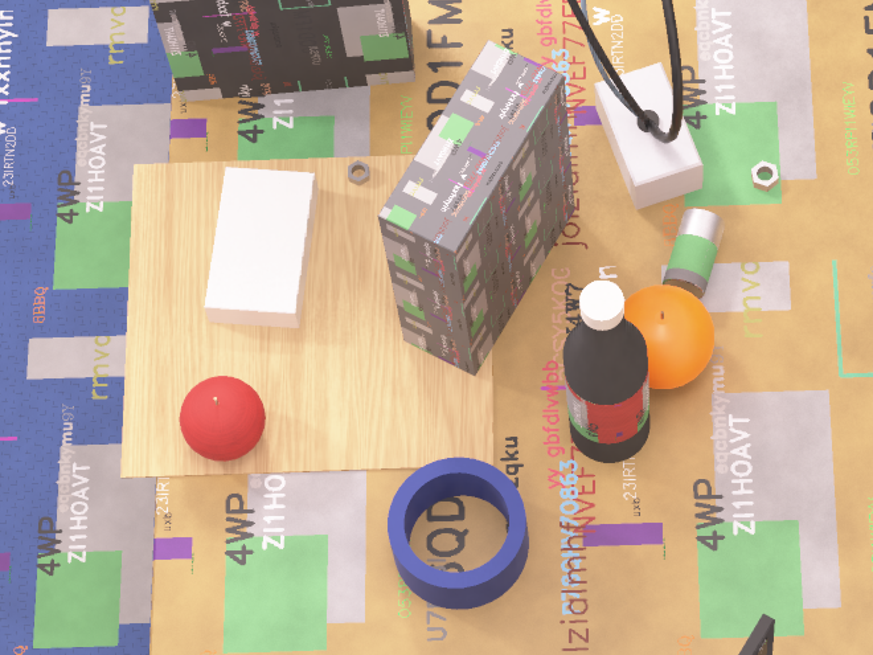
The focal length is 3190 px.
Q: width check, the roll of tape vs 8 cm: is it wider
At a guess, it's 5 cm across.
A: yep
